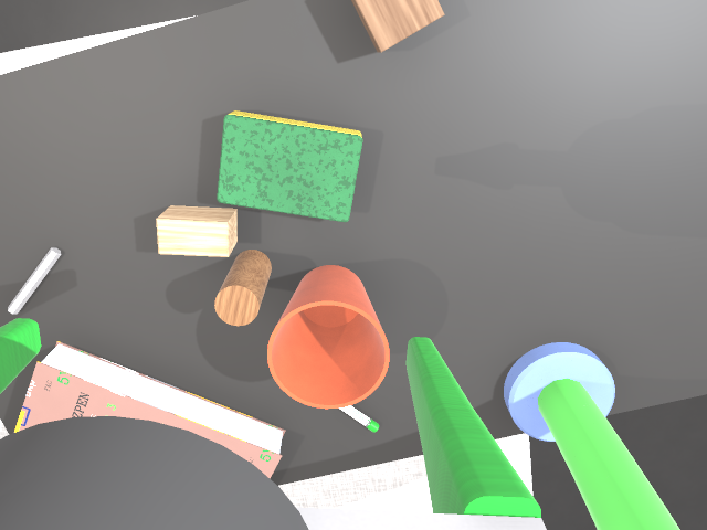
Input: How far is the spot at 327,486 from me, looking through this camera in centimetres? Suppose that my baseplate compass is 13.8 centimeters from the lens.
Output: 54.9
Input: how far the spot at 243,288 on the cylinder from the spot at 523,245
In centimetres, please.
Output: 22.6
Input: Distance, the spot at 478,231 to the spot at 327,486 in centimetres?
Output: 28.2
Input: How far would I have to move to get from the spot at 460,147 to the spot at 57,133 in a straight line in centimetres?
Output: 30.4
